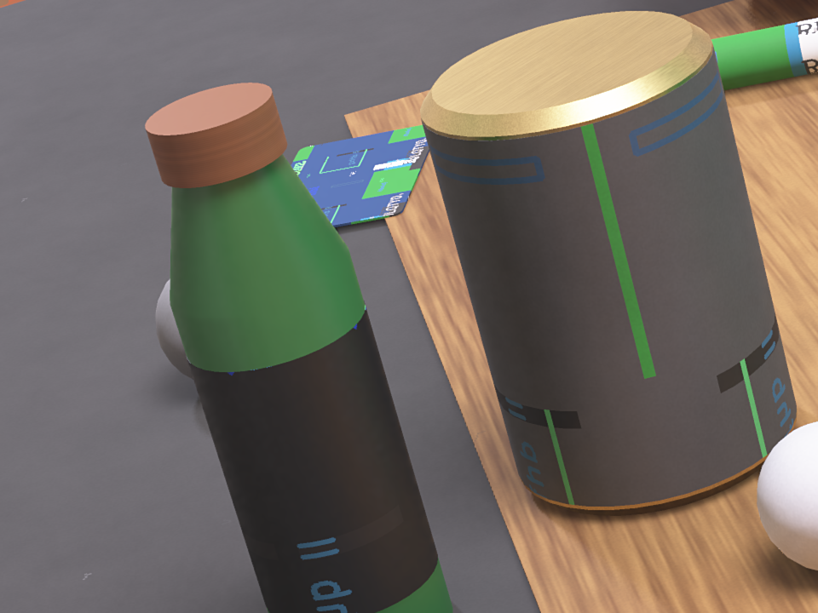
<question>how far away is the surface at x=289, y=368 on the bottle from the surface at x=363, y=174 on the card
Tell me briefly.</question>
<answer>Approximately 358 mm.</answer>
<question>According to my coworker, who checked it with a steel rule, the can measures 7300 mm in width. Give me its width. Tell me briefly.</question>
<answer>That 7300 mm doesn't fit this picture. I'd estimate 73 mm.</answer>
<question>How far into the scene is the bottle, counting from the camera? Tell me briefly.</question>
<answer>Close to 647 mm.</answer>
